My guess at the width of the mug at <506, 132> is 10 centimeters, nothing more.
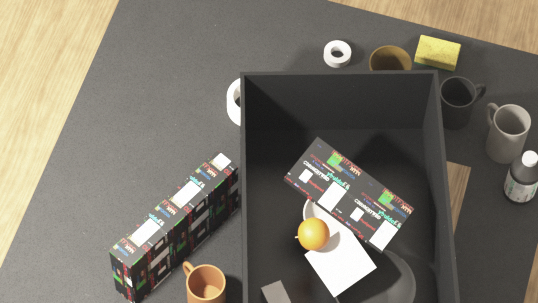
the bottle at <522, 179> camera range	293 centimeters
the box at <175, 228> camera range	279 centimeters
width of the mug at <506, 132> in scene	8 centimeters
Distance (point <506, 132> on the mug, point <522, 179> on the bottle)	19 centimeters
